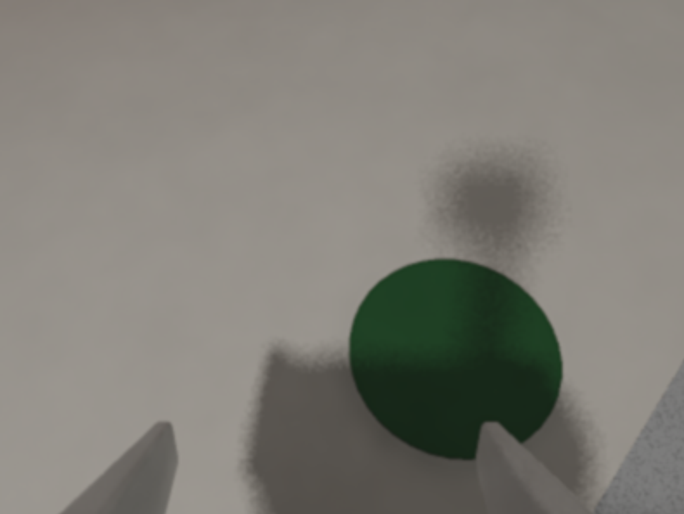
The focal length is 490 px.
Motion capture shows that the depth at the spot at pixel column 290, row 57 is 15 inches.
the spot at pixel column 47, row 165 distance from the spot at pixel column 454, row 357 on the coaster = 11.4 inches
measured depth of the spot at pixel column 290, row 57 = 15 inches
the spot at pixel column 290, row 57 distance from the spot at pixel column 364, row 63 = 2.3 inches
